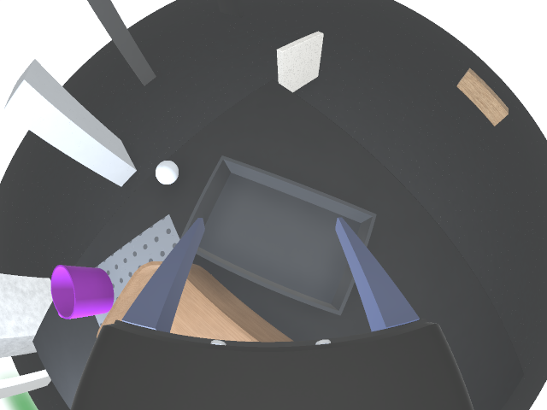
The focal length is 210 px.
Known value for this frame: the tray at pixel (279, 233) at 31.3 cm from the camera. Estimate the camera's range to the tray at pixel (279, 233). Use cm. 31.3 centimeters.
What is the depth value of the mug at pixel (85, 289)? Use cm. 23.2 centimeters.
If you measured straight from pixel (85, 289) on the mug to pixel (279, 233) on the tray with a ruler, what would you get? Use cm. 34.1 centimeters.
